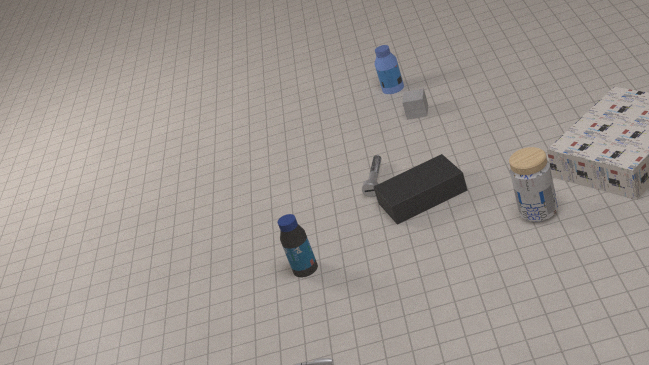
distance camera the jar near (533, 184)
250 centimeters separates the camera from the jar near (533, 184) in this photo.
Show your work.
Distance from the camera = 250.0 cm (from the question)
Answer: 250.0 cm
